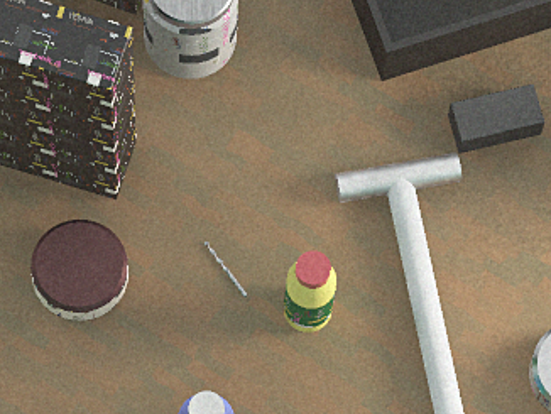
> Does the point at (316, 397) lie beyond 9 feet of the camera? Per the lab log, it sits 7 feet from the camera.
no
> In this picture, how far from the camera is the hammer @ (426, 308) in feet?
approx. 7 feet
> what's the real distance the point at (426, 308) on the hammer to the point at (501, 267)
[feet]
approx. 0.2 feet
